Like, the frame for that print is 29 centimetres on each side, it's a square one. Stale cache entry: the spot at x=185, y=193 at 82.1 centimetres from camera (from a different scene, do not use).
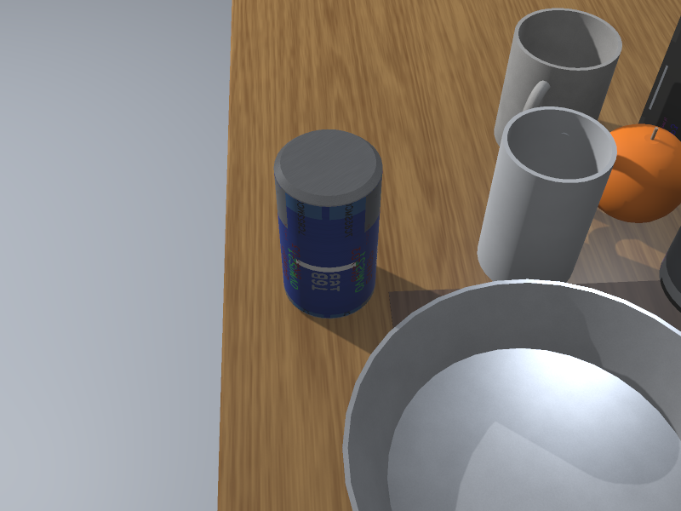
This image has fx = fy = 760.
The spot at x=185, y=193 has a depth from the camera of 186.4 centimetres.
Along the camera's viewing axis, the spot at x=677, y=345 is 47.3 centimetres out.
